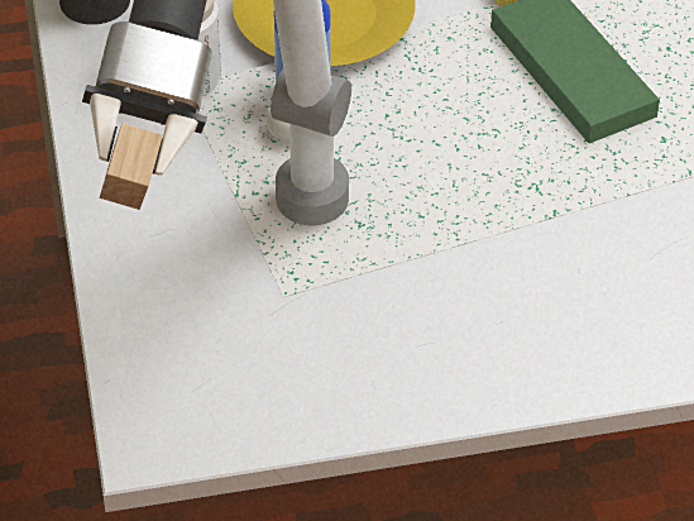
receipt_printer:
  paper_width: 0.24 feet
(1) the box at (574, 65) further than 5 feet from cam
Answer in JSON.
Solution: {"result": true}
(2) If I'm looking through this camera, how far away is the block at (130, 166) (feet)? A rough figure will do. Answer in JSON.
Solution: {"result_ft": 5}
